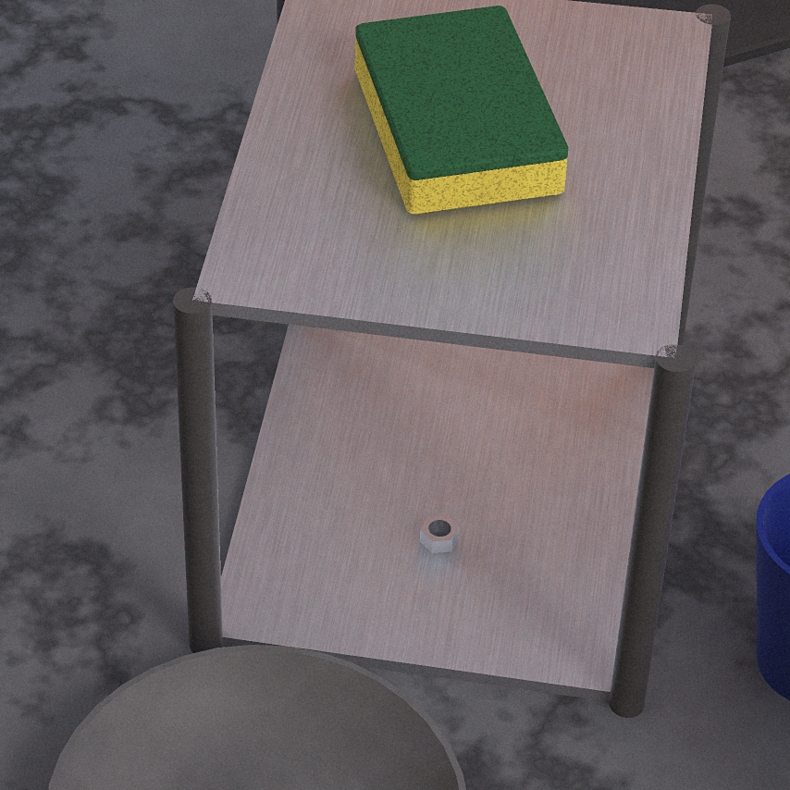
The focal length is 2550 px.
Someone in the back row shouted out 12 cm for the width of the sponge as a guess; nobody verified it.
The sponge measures 7.2 cm across.
